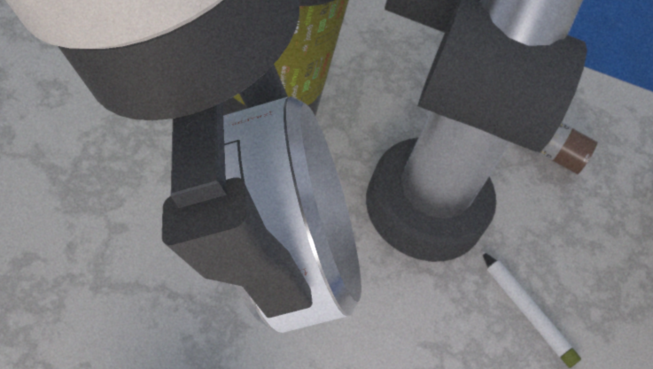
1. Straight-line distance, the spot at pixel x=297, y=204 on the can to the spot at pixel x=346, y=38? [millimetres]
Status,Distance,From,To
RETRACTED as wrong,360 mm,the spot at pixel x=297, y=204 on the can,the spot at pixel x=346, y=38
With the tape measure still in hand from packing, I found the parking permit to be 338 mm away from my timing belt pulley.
491
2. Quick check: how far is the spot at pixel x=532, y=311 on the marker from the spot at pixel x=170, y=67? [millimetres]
457
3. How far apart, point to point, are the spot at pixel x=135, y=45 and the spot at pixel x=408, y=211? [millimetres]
418
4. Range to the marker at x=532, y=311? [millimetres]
594
